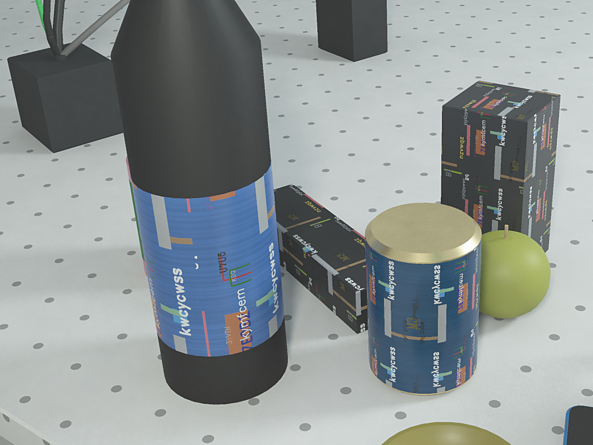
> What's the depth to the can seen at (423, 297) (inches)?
22.2 in.
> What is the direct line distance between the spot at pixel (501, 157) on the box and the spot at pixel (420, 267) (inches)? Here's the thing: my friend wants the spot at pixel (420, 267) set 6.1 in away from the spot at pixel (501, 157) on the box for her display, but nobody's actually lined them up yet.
6.4 in.
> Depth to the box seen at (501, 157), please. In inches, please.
26.6 in.
